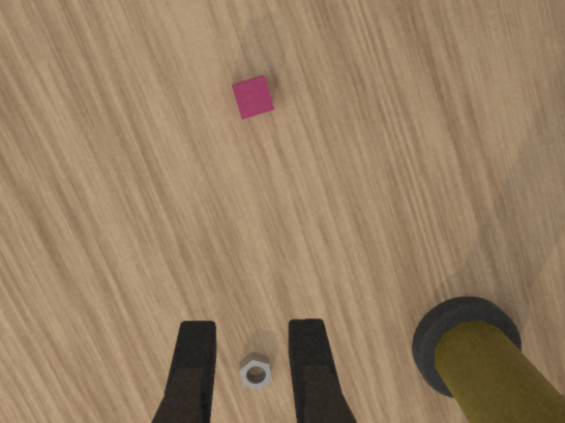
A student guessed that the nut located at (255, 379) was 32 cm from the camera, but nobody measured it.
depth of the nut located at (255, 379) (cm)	49.4
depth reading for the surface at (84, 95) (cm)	41.9
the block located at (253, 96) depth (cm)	40.7
